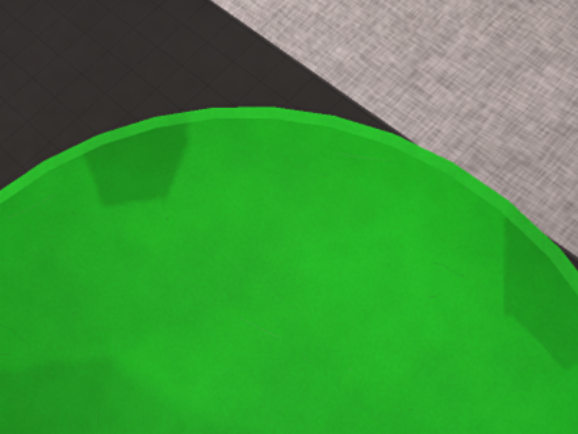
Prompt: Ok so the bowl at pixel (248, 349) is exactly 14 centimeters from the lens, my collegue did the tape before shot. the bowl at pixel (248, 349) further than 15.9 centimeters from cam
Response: no

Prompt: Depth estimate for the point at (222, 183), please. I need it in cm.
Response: 13.9 centimeters

